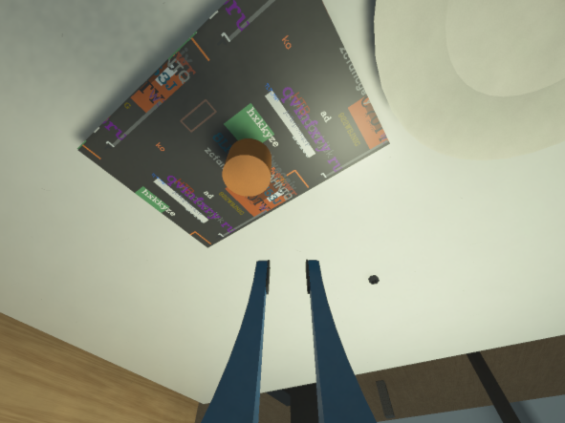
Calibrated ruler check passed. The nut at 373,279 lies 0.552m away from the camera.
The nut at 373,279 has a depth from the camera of 0.552m.
